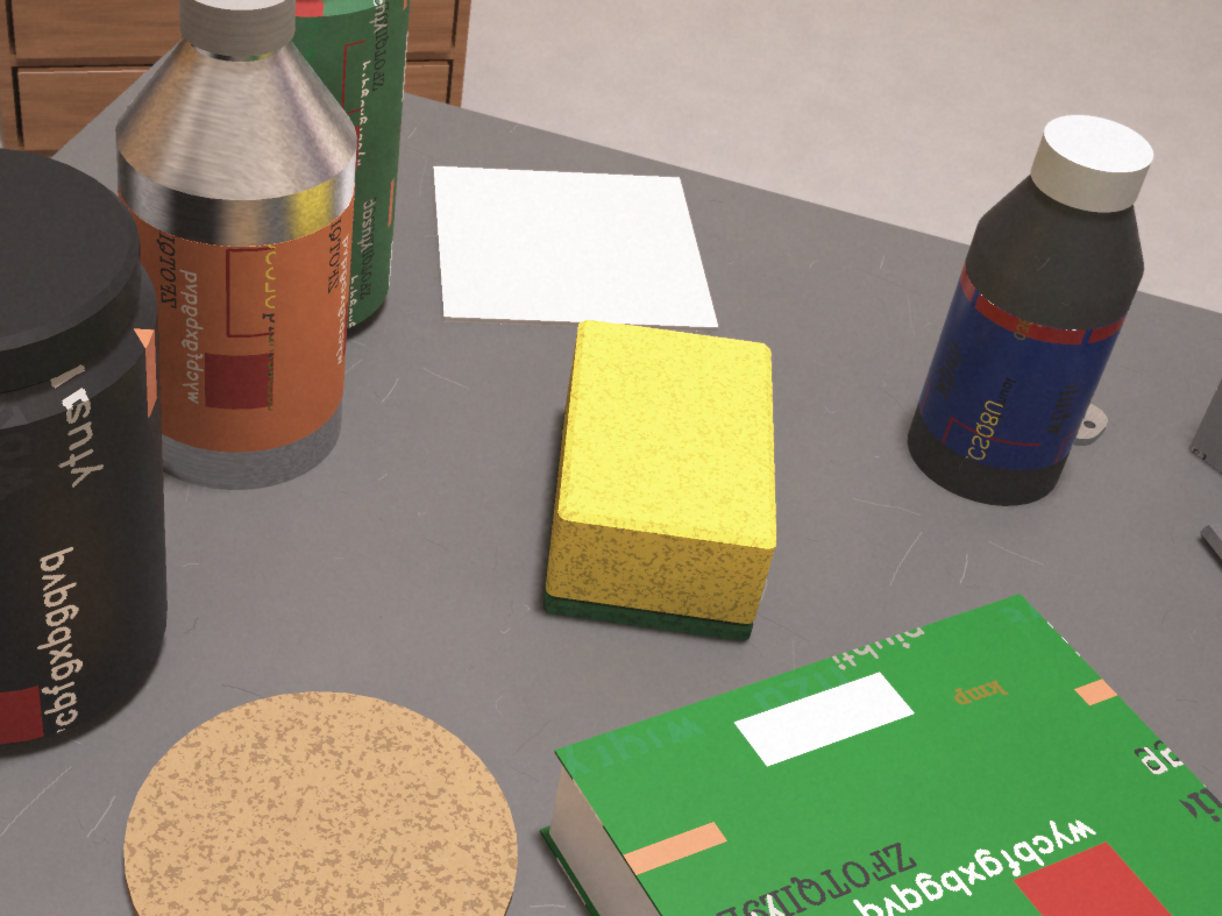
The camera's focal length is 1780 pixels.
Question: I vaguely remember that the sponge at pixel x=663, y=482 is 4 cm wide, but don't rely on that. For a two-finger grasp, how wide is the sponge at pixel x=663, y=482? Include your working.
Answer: Depth ≈ 49.1 cm
Opposite edges: (559, 465), (774, 495)
Span in pixels = √((774 − 559)² + (495 − 465)²) = 217 px
True span = depth × span in pixels / focal length = 49.1 × 217 / 1780 = 6.0 cm
